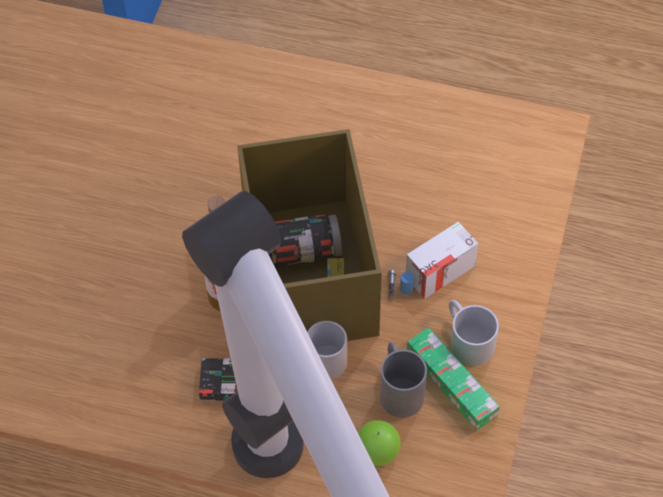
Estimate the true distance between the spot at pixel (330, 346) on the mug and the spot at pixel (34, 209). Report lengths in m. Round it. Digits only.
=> 0.6
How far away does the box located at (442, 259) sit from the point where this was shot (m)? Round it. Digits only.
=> 2.7
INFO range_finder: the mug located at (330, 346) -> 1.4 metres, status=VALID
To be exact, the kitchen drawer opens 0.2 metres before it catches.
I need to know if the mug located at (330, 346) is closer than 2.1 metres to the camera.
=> Yes
